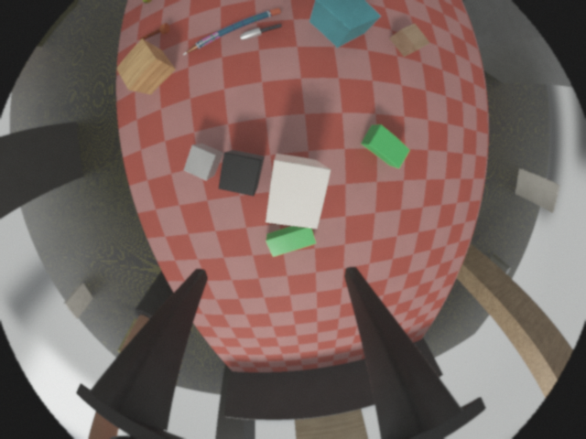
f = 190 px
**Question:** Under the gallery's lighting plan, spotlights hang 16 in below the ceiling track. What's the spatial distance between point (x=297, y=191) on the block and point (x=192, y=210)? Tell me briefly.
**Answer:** About 7.1 in apart.

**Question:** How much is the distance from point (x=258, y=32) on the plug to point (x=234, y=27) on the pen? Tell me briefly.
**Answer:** I'd say 1.4 in.

